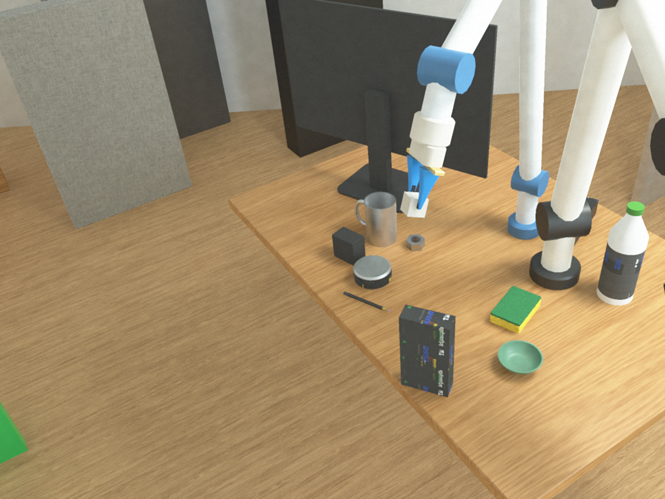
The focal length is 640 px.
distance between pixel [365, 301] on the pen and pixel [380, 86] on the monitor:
0.531 m
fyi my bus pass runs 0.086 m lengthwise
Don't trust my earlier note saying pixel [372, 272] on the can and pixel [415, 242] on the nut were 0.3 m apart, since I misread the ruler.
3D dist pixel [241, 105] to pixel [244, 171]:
0.782 m
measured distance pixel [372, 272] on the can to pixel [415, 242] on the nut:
0.155 m
